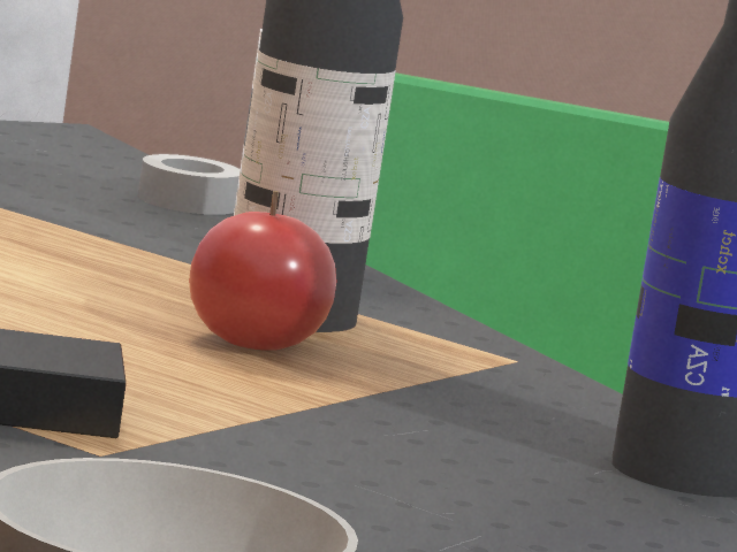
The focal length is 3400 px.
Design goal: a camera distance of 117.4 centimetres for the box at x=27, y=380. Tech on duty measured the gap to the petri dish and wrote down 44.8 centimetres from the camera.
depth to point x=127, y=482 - 108.9 centimetres.
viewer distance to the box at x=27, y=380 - 125.1 centimetres.
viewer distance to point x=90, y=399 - 125.5 centimetres.
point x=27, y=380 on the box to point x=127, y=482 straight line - 17.1 centimetres.
